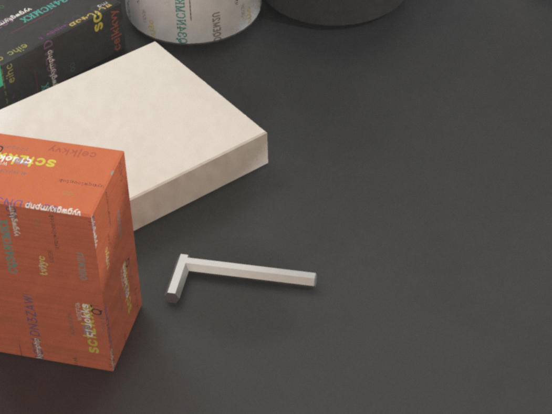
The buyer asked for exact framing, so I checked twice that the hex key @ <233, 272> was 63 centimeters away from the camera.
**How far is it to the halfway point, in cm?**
31.5 centimeters.

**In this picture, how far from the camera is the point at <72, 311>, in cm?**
About 57.4 centimeters.

